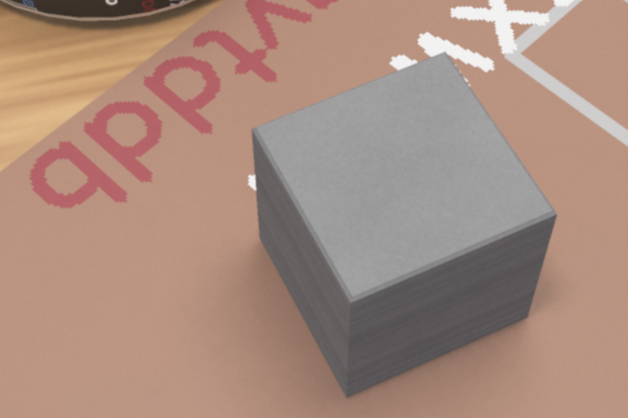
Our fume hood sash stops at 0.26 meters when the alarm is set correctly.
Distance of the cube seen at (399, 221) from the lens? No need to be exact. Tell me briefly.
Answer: Somewhere near 0.22 meters.
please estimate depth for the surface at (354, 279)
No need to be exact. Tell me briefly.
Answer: 0.22 meters or so.
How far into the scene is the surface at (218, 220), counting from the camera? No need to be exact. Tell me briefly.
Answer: Maybe 0.27 meters.
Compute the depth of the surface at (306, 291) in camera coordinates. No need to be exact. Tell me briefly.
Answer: The surface at (306, 291) sits about 0.24 meters away.
